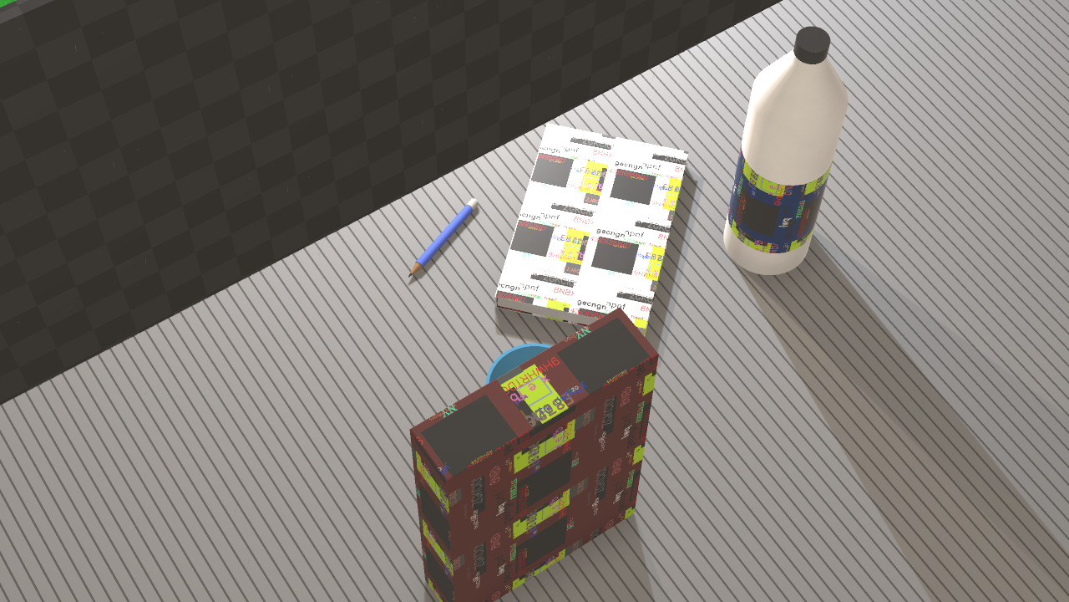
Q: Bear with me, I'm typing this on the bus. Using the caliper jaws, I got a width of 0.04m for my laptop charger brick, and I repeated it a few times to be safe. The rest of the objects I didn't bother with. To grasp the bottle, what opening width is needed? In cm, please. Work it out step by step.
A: Depth ≈ 156.6 cm
Endpoints: (741, 141), (833, 159)
Apparent span = √((833 - 741)² + (159 - 141)²) = 94 px
Focal length ≈ 1680 px
True span = depth · apparent span / focal length = 156.6 · 94 / 1680 = 8.8 cm
